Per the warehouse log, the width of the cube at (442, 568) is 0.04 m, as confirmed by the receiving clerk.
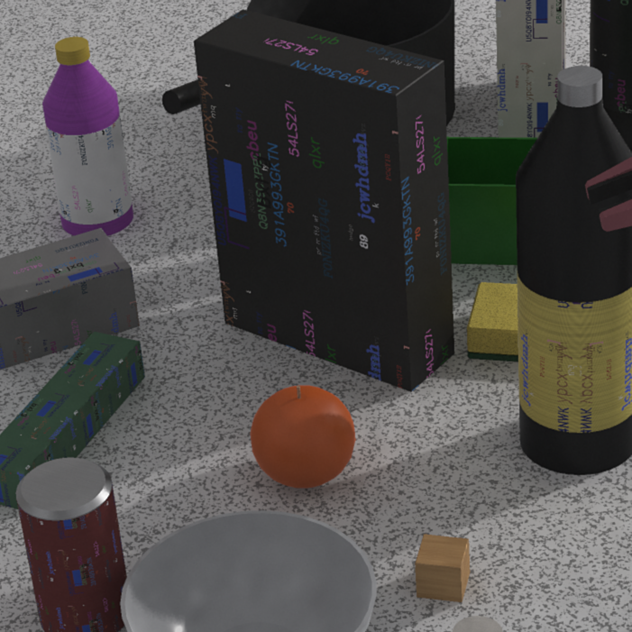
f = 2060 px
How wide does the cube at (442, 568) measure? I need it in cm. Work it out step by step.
Actual size = 4.0 cm, as given
Answer: 4.0 cm
